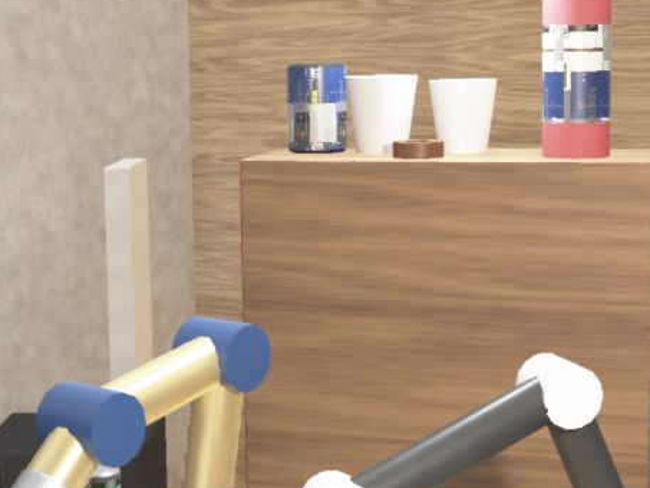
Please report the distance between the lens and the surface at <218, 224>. About 5.12 m
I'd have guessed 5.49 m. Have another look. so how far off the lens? About 5.12 m
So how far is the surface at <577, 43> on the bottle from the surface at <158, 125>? About 3.42 m
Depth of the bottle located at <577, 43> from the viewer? About 1.67 m
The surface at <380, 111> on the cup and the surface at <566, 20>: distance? About 0.25 m
